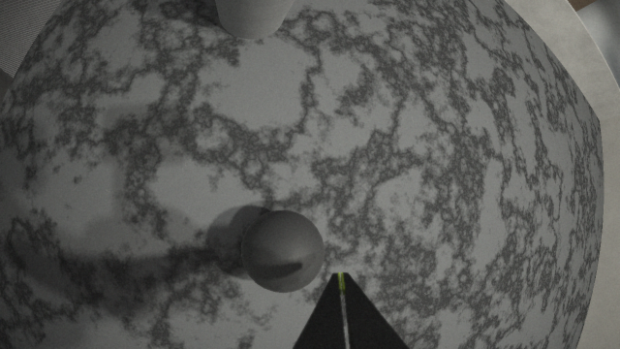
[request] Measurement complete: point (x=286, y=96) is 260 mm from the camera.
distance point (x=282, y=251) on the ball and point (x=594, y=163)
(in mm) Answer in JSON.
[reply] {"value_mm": 902}
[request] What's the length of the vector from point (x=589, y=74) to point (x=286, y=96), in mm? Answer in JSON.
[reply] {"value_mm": 862}
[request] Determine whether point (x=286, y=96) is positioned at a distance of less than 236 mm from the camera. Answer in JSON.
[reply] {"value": false}
